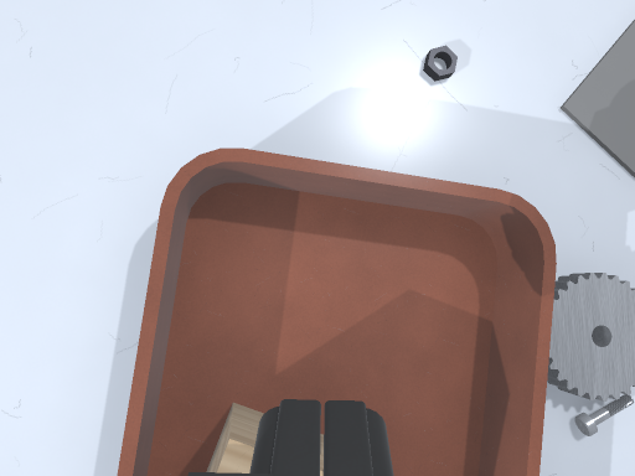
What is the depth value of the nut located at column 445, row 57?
24.8 cm
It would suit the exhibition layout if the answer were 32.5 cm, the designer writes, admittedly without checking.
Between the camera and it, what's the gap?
24.8 cm
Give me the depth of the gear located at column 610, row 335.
23.4 cm
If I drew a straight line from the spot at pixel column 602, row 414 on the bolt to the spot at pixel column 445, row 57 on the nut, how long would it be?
17.3 cm
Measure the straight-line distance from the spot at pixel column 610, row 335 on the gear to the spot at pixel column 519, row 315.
5 cm
